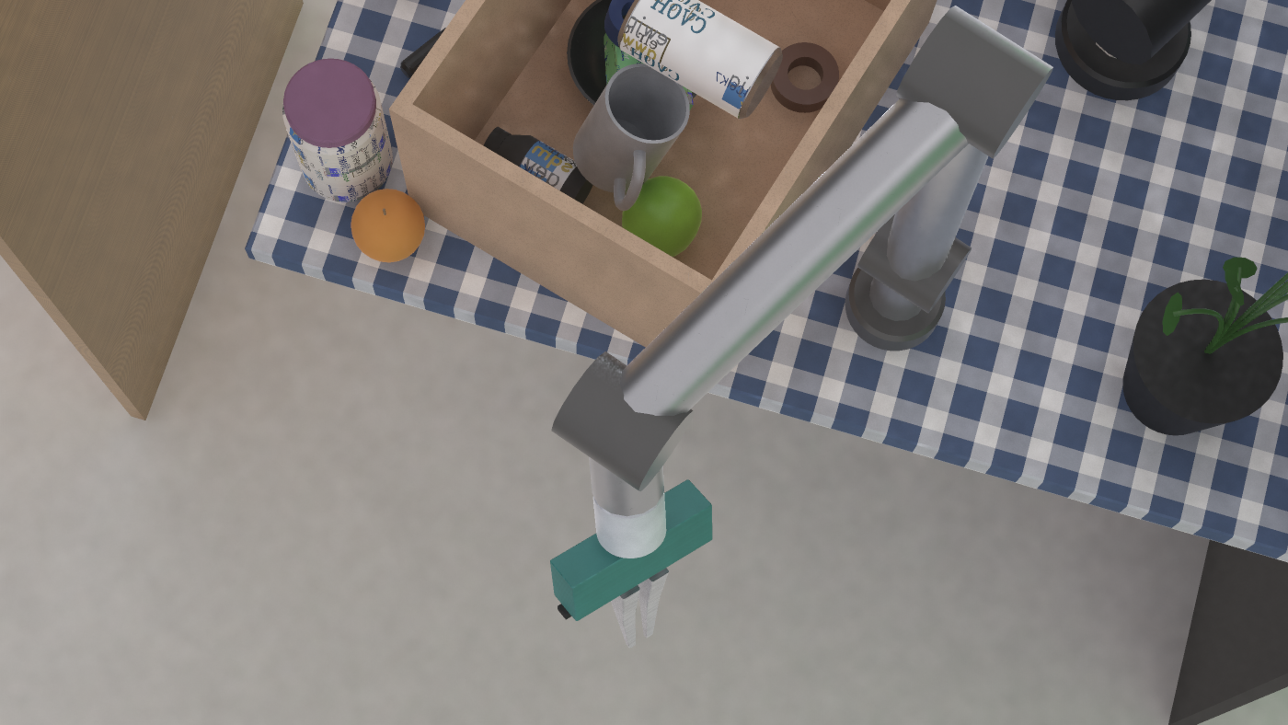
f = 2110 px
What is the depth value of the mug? Depth: 1.8 m.
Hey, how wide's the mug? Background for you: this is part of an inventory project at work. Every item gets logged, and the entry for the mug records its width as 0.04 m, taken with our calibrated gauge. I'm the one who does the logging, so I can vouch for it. That's given as 0.04 m.
